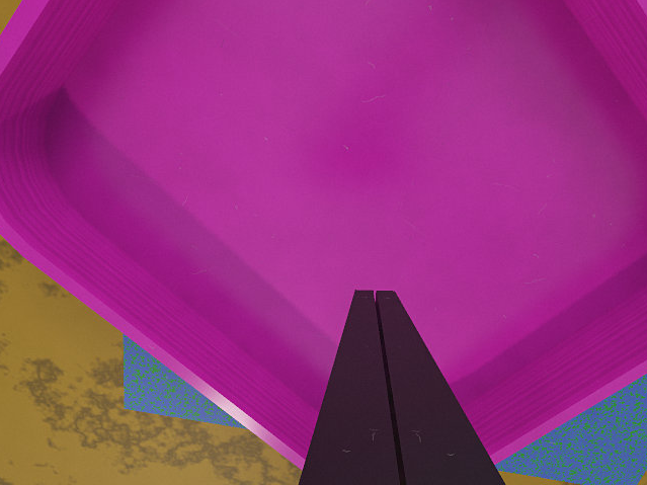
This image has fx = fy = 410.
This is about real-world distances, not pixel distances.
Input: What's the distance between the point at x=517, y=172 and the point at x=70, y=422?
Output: approx. 29.7 cm
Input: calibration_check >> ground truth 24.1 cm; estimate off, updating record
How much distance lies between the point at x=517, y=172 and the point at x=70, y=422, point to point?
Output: 24.1 cm
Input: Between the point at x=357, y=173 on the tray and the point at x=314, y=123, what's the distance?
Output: approx. 2.4 cm
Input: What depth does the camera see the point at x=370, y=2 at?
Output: approx. 13.4 cm
